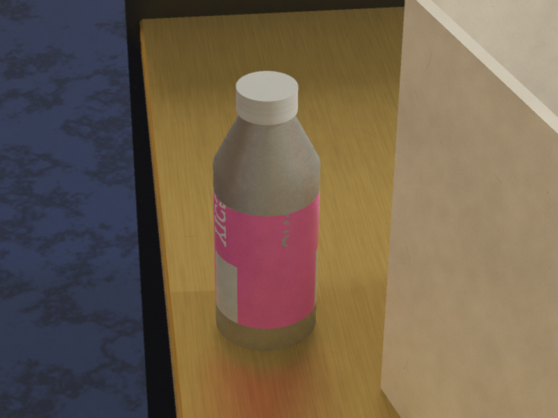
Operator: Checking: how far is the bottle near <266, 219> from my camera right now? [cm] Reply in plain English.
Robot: The z-distance from the camera to the bottle near <266, 219> is 70.5cm.
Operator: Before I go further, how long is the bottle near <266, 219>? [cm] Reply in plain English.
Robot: Along its longest axis, the bottle near <266, 219> measures 14.9cm.
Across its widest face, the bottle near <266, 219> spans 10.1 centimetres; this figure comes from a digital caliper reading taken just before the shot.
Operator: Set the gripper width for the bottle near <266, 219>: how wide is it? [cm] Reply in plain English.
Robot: Width-wise, the bottle near <266, 219> comes in at 10.1cm.
